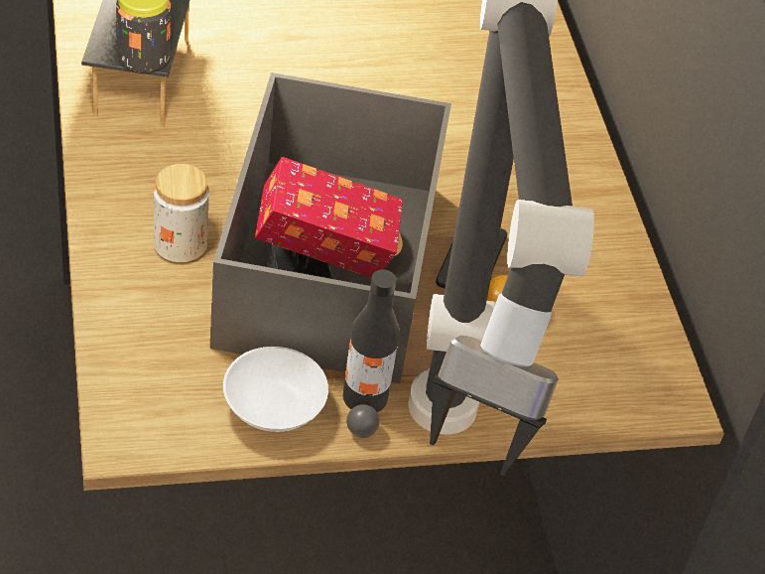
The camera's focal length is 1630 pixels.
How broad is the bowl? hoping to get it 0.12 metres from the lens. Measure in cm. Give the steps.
Depth ≈ 211.1 cm
Edges: (223, 389), (327, 389)
Span in pixels = 327 - 223 = 104 px
Real span = depth × span in pixels / focal length = 211.1 × 104 / 1630 = 13.5 cm
